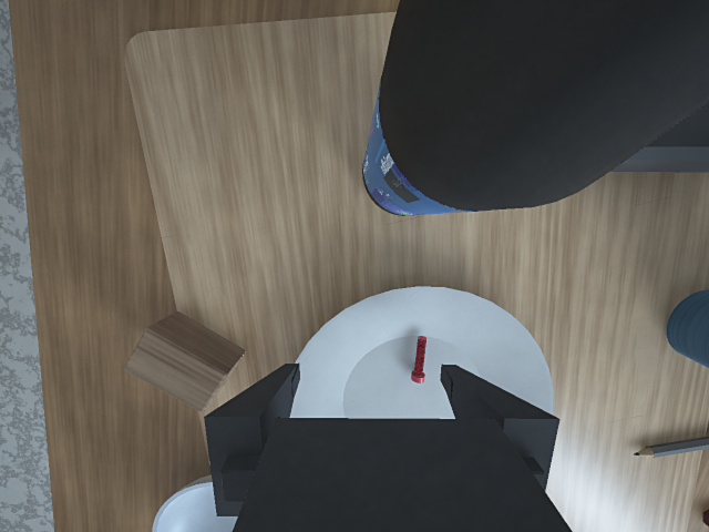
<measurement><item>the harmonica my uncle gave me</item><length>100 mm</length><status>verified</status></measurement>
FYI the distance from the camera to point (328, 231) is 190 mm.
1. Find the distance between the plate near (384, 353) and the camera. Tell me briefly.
Depth: 203 mm.
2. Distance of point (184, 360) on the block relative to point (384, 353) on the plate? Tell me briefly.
Straight line: 141 mm.
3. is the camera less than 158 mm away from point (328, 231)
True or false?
False
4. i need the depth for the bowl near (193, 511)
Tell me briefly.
It's 224 mm away.
